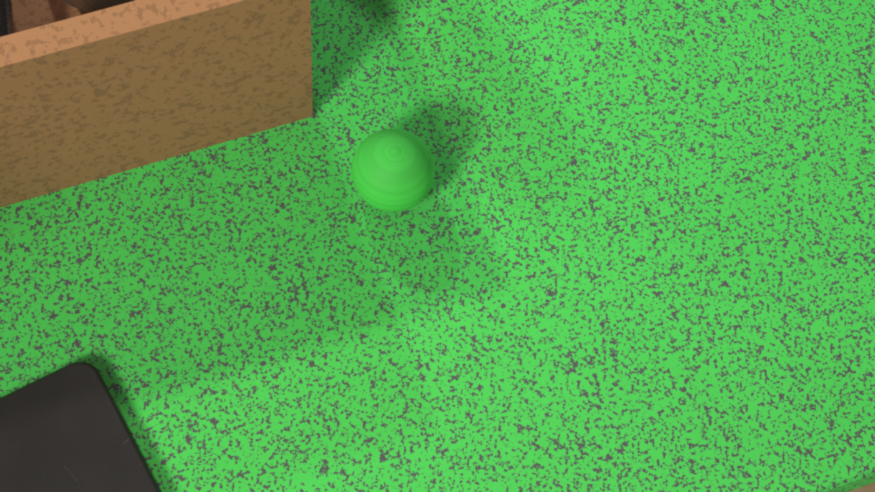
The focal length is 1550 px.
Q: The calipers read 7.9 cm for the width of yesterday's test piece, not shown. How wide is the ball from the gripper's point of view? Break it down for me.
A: Distance ≈ 72.6 cm
Edges: (351, 170), (434, 170)
Span in the image = 434 - 351 = 83 px
True span = distance × span in the image / focal length = 72.6 × 83 / 1550 = 3.9 cm
